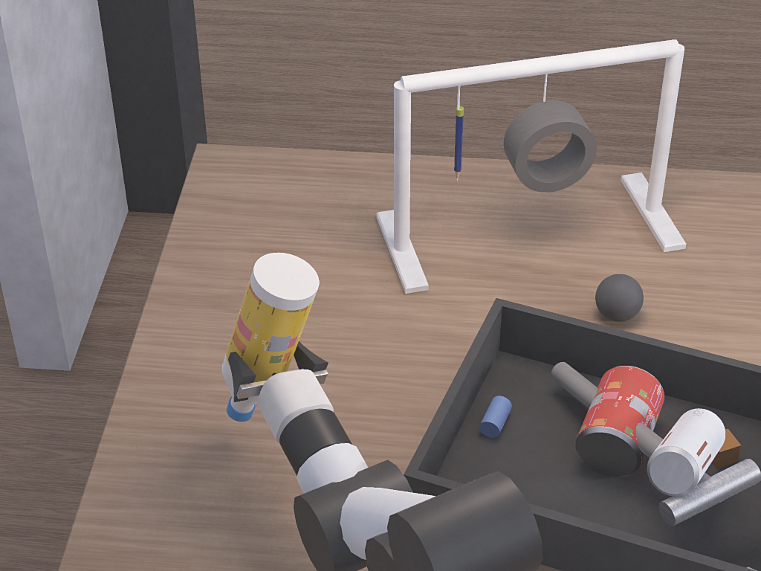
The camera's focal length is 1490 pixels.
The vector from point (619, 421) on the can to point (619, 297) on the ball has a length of 0.24m.
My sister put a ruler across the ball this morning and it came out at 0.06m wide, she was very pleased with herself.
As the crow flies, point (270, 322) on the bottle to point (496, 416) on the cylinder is 0.33m.
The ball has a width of 0.06m.
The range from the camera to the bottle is 1.61m.
